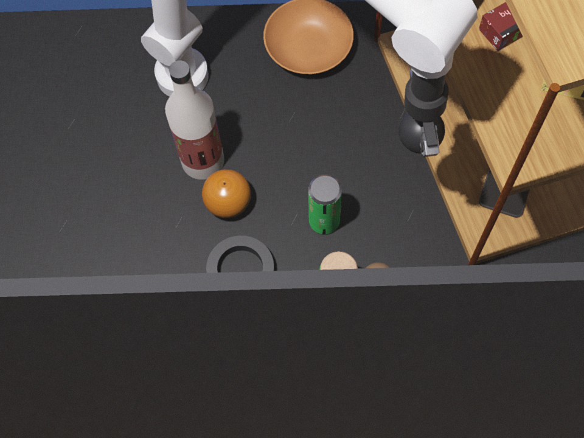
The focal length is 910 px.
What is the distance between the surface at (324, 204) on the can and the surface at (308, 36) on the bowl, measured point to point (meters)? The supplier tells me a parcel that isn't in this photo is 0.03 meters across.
0.42 meters
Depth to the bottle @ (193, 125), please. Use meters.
1.42 meters
